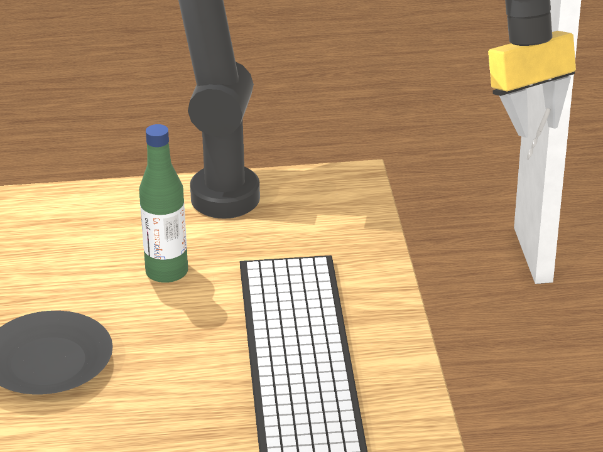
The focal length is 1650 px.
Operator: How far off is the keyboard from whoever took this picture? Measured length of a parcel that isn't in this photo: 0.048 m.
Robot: 2.14 m.
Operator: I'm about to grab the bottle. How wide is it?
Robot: 0.06 m.
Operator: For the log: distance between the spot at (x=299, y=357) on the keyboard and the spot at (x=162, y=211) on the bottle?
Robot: 0.28 m.
